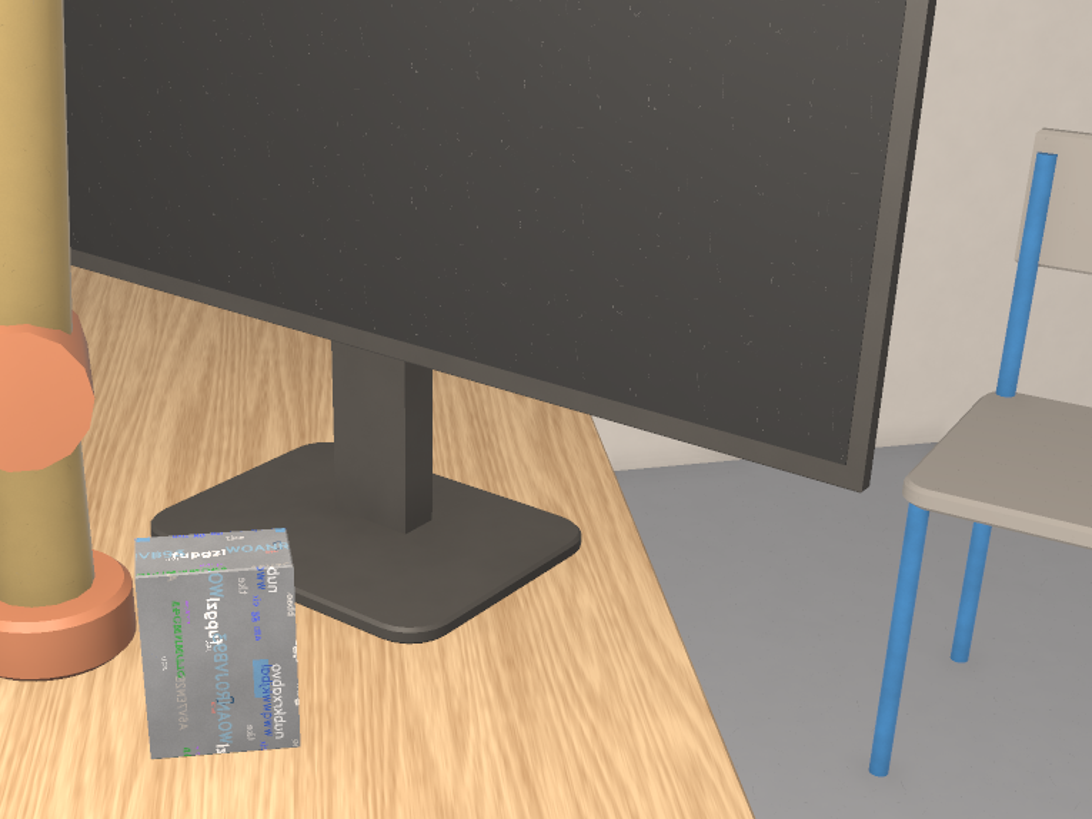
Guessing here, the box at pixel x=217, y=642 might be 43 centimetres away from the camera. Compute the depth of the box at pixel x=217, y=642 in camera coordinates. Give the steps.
True span ≈ 10.6 cm
Opposite edges: (210, 533), (229, 752)
Span in pixels = sqrt((229 - 210)^2 + (752 - 533)^2) = 220 px
Focal length ≈ 1650 px
Depth = focal length * true span / span in pixels = 1650 * 10.6 / 220 = 79.5 cm
